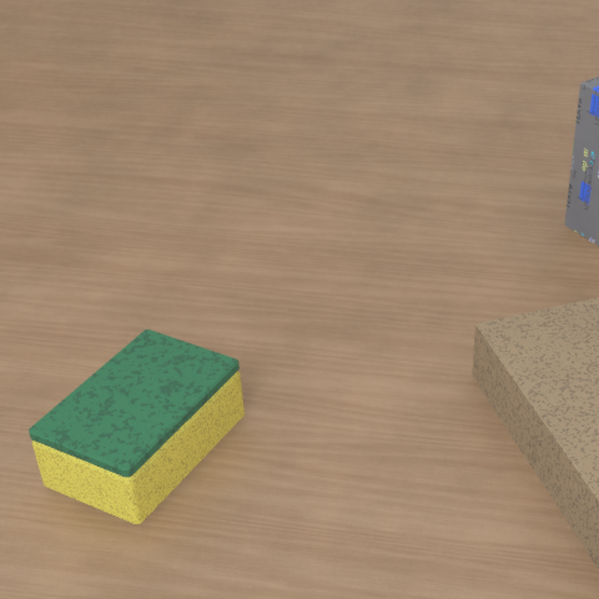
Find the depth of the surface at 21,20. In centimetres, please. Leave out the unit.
99.2
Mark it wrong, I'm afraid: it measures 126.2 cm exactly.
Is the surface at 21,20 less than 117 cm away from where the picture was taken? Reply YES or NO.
NO
